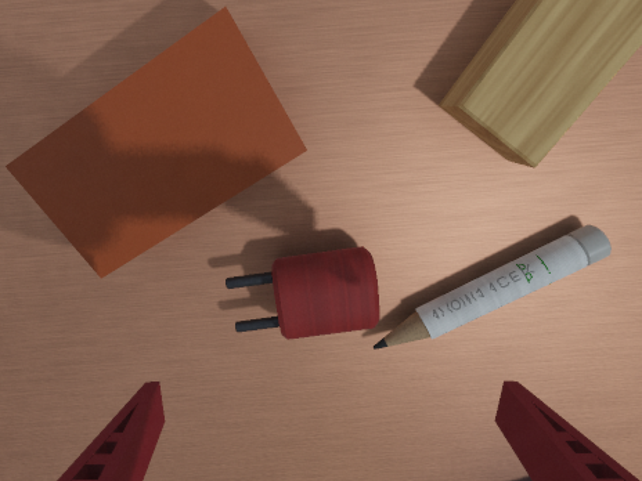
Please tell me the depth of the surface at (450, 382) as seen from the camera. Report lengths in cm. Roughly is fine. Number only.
19
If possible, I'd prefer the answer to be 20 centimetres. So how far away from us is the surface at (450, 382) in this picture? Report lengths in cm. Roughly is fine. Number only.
19
